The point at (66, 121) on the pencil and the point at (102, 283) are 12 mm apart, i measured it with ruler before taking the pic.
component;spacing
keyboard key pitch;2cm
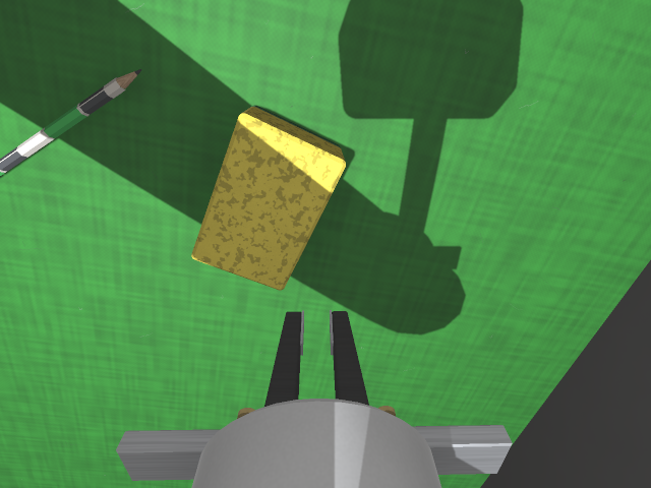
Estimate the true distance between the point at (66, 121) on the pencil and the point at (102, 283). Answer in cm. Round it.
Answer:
It looks closer to 12cm, so I'd double-check that 12 mm.
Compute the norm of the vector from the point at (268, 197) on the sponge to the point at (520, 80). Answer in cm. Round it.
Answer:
16cm
